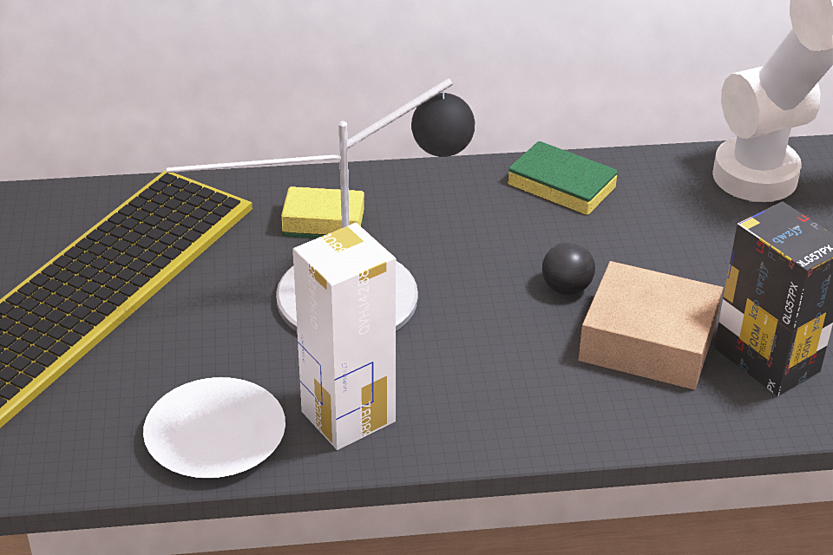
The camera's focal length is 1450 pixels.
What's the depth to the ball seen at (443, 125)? The ball seen at (443, 125) sits about 1.48 meters away.
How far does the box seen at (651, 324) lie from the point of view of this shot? 1.51 meters or so.
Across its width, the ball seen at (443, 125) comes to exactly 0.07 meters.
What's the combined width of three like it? That comes to 0.21 meters.
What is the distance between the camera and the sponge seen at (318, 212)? The camera is 1.81 meters from the sponge seen at (318, 212).
